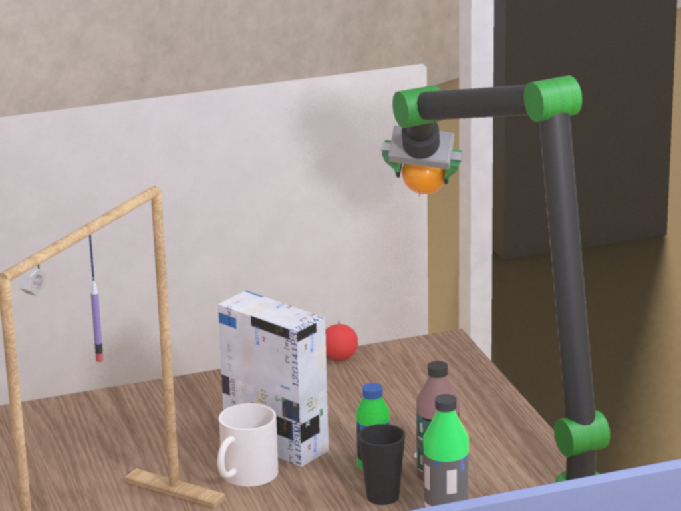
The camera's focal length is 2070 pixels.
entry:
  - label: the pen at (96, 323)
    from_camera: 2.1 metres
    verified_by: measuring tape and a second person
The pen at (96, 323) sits 2.1 metres from the camera.
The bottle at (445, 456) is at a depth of 2.2 metres.
